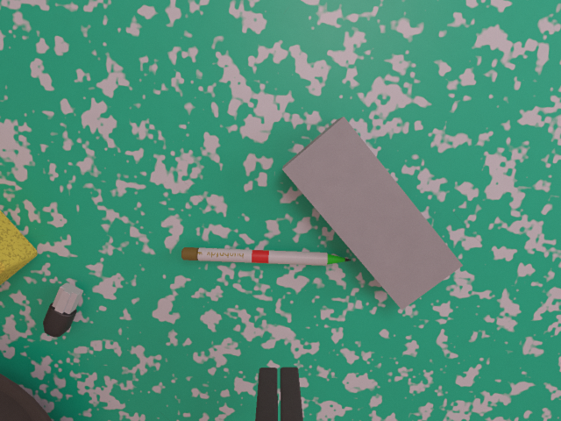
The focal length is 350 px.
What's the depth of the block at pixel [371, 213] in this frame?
approx. 187 millimetres
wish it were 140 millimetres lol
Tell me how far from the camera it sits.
approx. 187 millimetres
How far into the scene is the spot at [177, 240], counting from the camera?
approx. 218 millimetres
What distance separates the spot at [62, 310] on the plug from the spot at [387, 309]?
approx. 203 millimetres
